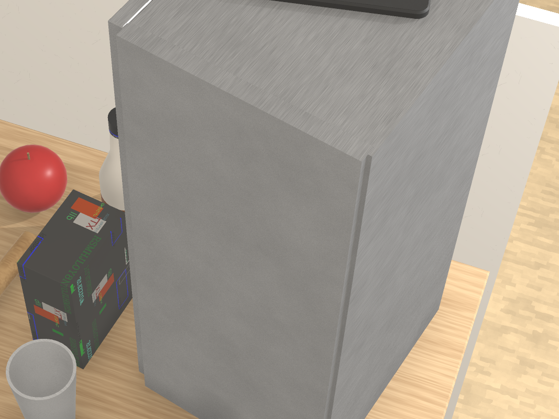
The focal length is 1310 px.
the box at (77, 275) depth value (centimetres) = 127.2
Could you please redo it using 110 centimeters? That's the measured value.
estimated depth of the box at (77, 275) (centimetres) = 110
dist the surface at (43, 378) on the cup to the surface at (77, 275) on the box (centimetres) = 11.1
